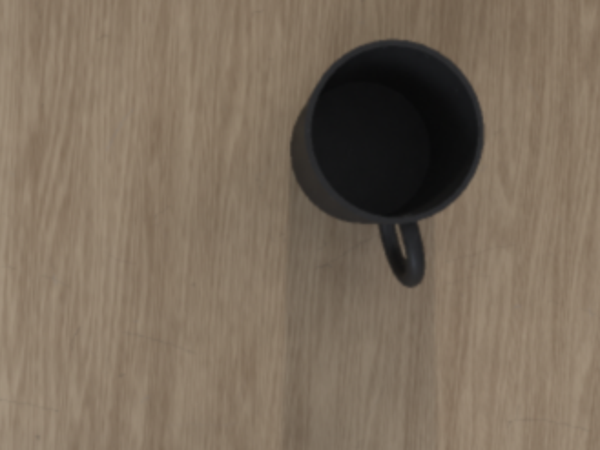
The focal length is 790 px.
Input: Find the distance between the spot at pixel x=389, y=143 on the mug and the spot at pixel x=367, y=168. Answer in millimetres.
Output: 20 millimetres
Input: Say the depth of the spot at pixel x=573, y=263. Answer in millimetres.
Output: 493 millimetres
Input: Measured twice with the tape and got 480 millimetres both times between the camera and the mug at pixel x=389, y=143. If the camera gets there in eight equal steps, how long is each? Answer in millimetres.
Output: 60 millimetres
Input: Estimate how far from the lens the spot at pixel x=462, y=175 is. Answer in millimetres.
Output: 394 millimetres
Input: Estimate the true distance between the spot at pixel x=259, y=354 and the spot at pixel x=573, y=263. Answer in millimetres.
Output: 206 millimetres
